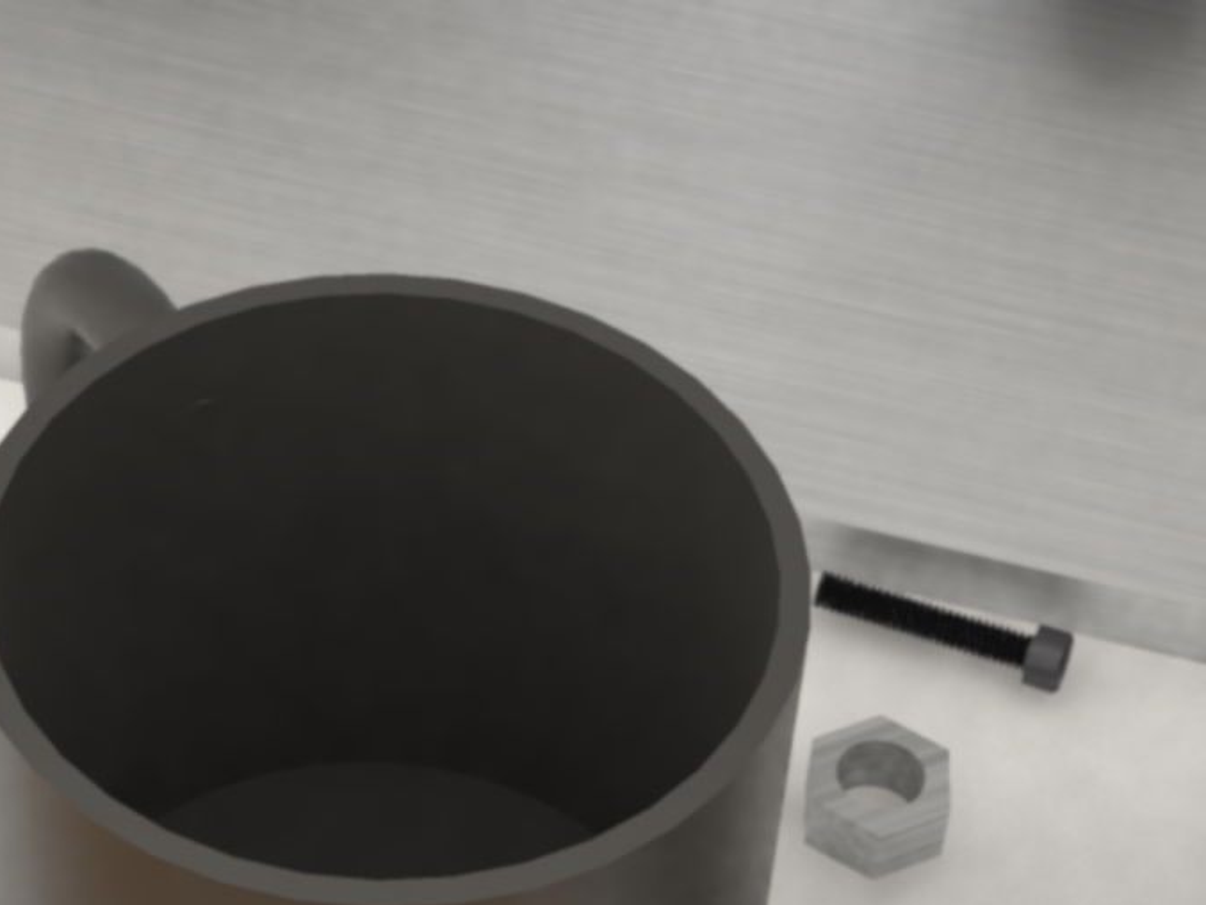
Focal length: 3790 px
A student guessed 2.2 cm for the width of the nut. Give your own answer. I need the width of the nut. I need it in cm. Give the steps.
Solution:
Distance ≈ 43.9 cm
Endpoints: (805, 794), (947, 799)
Span in the image = √((947 − 805)² + (799 − 794)²) = 142 px
Real span = distance × span in the image / focal length = 43.9 × 142 / 3790 = 1.6 cm
